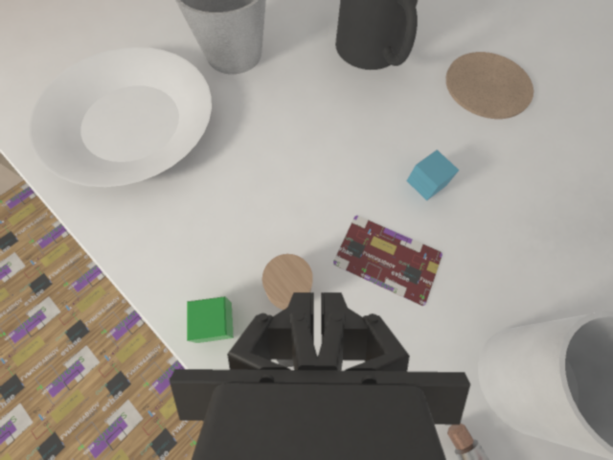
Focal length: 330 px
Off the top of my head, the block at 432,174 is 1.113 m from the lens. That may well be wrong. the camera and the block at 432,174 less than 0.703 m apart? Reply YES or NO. YES
